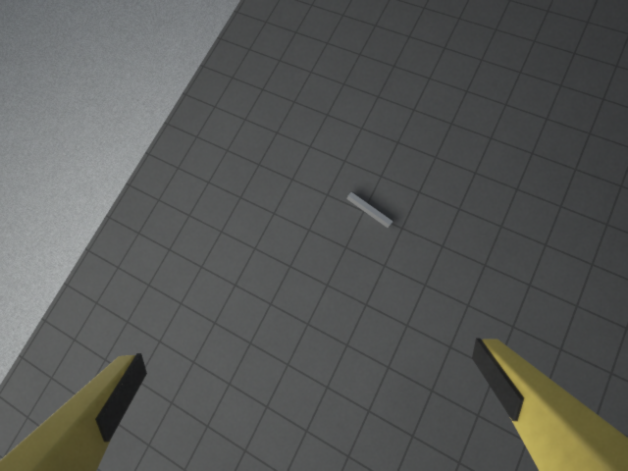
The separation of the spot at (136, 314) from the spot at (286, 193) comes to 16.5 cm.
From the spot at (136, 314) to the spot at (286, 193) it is 16.5 cm.
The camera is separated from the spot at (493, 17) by 31.6 cm.
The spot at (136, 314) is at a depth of 29.1 cm.
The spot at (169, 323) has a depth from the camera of 28.6 cm.
